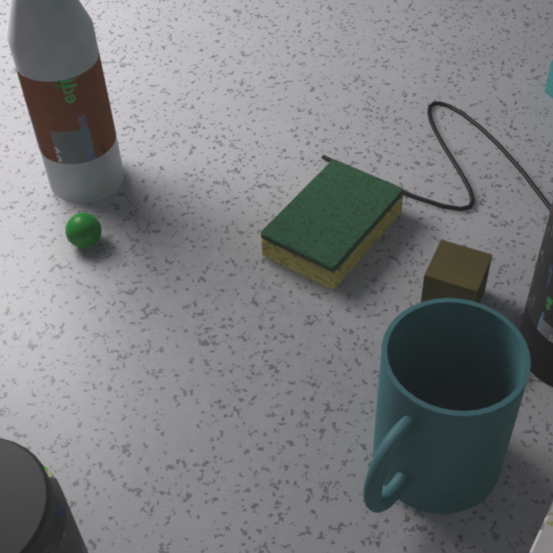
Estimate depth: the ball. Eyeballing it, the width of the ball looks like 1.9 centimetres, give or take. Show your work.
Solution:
Real size ≈ 2.6 cm
Edges: (65, 230), (101, 230)
Size in the image = 101 − 65 = 36 px
Focal length ≈ 900 px
Depth = focal length × real size / size in the image = 900 × 2.6 / 36 = 65.0 cm
